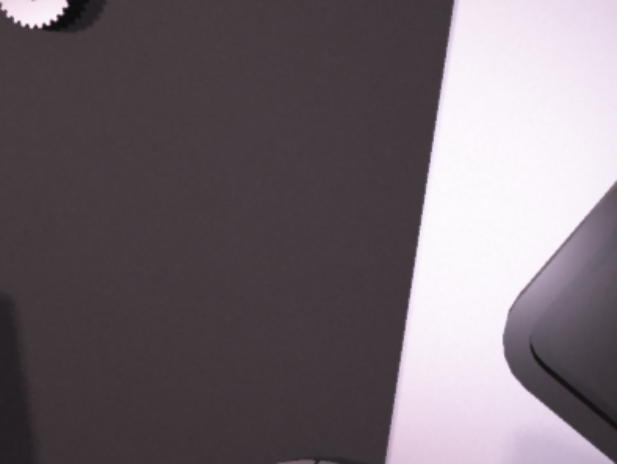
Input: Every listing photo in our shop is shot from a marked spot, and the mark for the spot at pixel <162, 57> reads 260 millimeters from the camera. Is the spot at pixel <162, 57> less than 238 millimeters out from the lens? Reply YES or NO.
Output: NO
